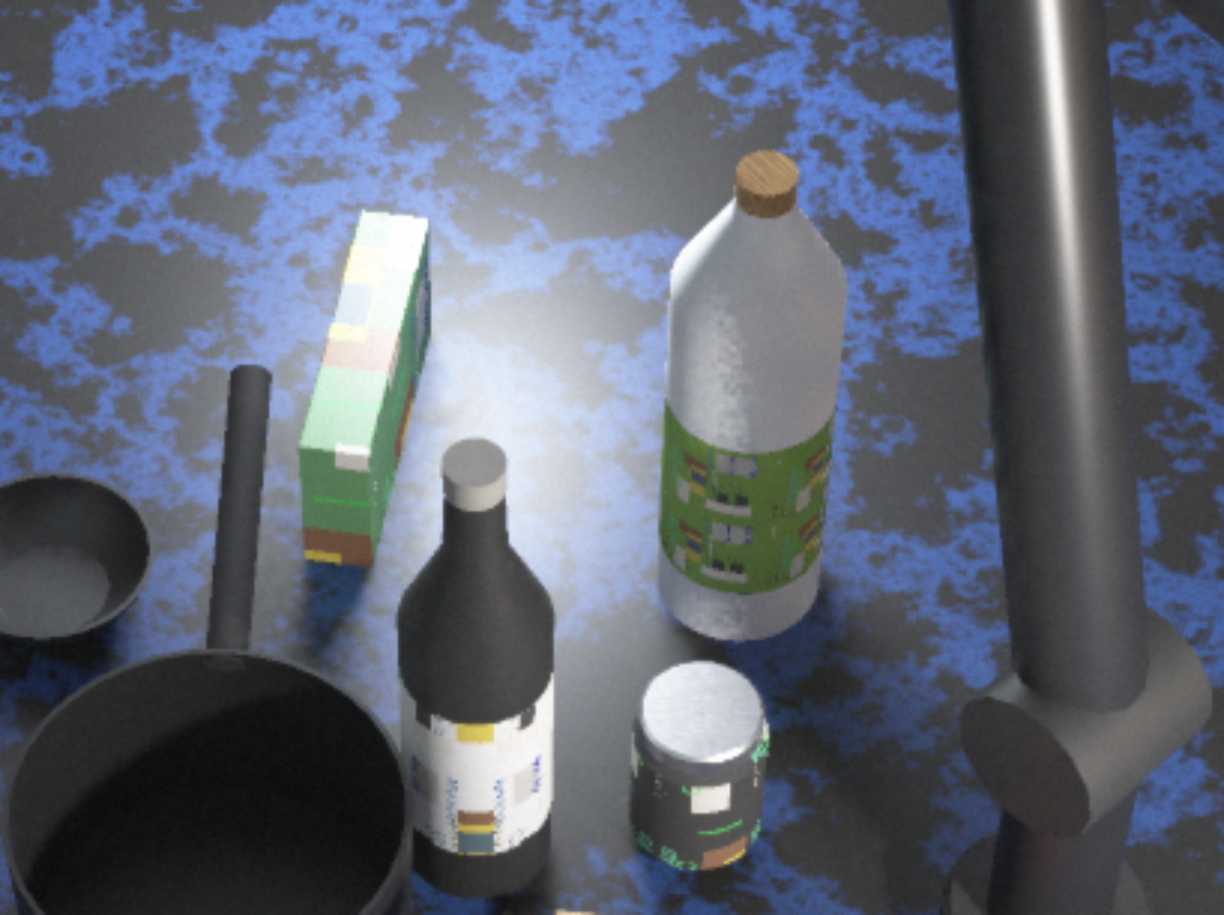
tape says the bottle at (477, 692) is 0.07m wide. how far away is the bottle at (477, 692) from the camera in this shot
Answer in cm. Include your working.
Physical size ~ 7.0 cm (given)
Opposite edges: (399, 668), (552, 668)
Size in the image = 552 - 399 = 153 px
Focal length ~ 4060 px
Depth = focal length * physical size / size in the image = 4060 * 7.0 / 153 = 185.8 cm
